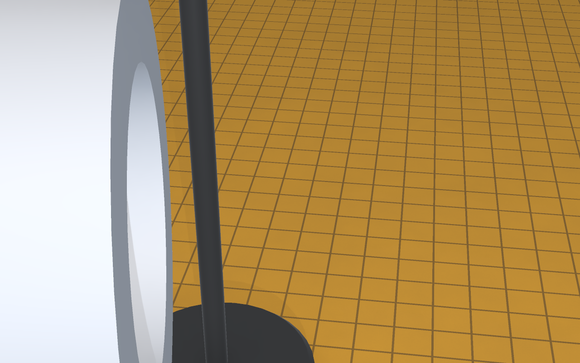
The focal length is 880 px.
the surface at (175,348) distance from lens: 47 cm
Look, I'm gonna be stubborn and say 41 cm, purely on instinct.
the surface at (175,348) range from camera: 47 cm
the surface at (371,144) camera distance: 68 cm
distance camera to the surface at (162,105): 25 cm
